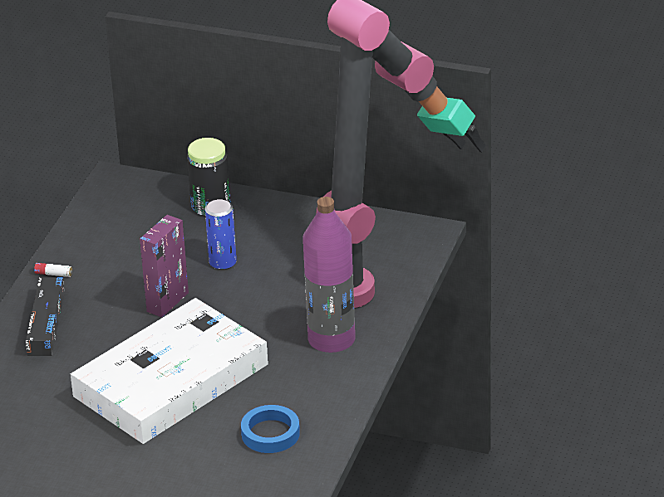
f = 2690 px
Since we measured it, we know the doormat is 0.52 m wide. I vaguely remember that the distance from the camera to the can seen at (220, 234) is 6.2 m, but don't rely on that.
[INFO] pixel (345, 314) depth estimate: 4.91 m
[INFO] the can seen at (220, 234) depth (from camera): 5.11 m
